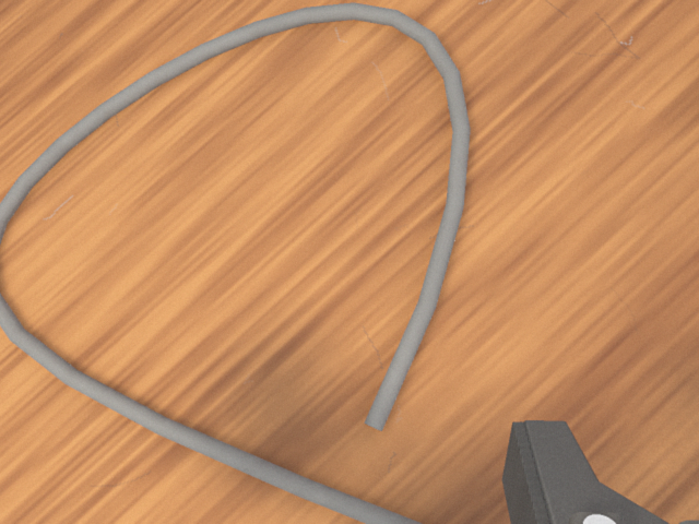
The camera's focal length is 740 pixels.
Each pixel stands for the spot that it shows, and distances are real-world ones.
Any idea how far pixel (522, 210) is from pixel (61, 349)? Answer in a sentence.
The distance from pixel (522, 210) to pixel (61, 349) is 0.159m.

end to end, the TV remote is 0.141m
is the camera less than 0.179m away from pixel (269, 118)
no

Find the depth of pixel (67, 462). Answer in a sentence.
Relative to the camera, pixel (67, 462) sits at a depth of 0.237m.

